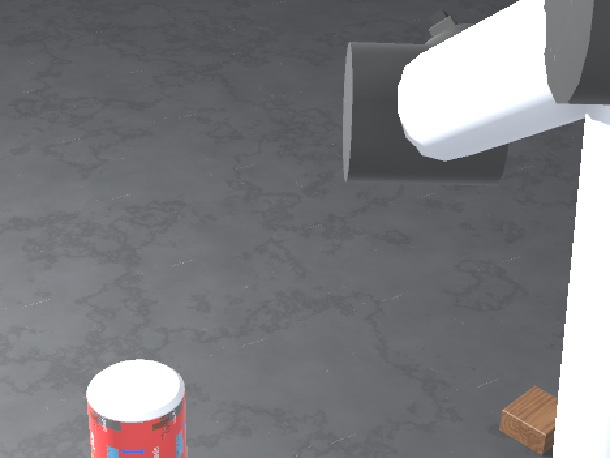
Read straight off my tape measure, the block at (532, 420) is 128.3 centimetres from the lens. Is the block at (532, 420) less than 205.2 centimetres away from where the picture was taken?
yep
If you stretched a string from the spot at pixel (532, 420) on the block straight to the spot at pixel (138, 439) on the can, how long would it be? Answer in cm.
about 44.5 centimetres
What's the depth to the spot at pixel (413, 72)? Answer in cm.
about 88.4 centimetres
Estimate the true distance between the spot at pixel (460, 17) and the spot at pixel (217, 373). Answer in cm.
about 129.5 centimetres
